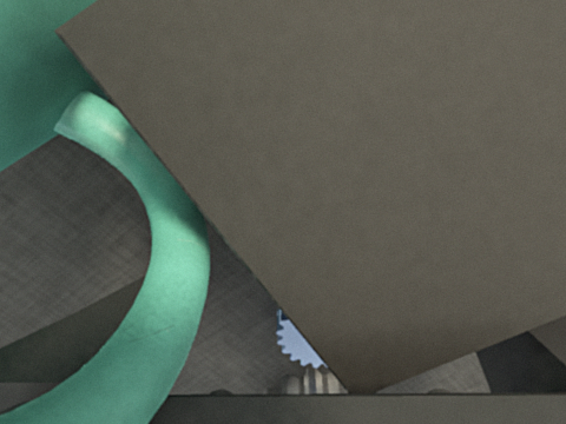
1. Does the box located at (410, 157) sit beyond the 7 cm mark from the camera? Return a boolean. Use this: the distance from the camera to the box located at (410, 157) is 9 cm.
true
